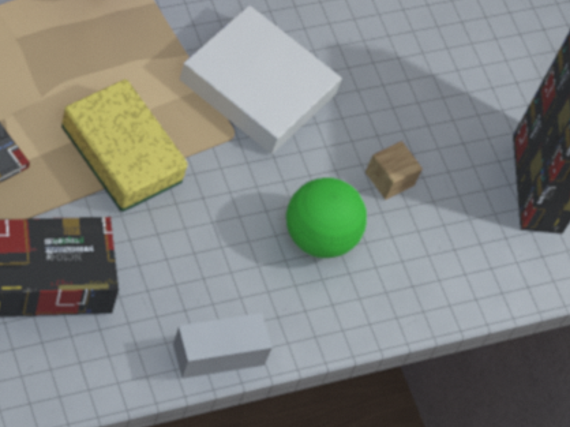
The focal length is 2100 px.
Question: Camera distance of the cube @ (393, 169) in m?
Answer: 1.77

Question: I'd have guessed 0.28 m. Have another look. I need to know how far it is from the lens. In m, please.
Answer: 1.77

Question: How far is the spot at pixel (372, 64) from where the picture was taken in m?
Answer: 1.86

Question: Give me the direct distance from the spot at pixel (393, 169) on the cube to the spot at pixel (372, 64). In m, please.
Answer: 0.13

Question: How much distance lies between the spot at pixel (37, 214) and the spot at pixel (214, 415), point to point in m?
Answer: 0.92

